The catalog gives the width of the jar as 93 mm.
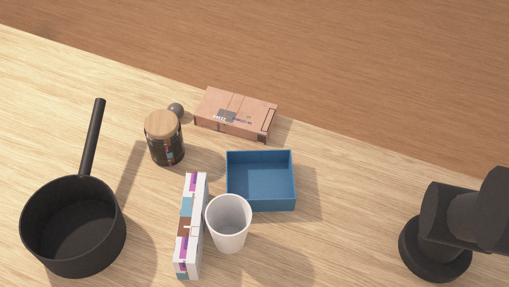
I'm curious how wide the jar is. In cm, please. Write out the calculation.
Physical size ~ 9.3 cm, as given
No estimate is needed, so the answer is 9.3 cm.
